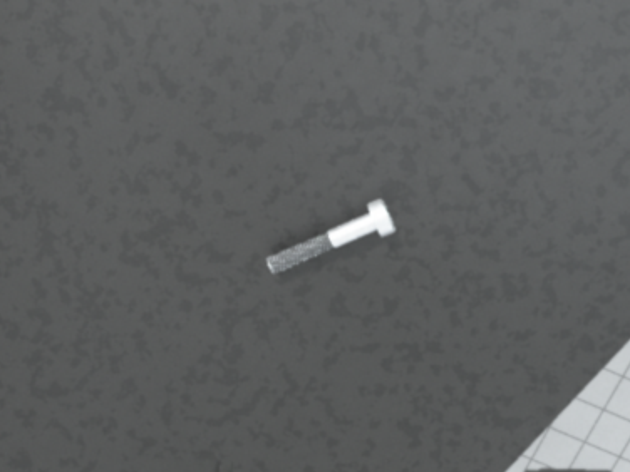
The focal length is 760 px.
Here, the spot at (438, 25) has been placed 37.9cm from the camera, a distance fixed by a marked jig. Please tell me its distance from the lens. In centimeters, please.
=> 37.9cm
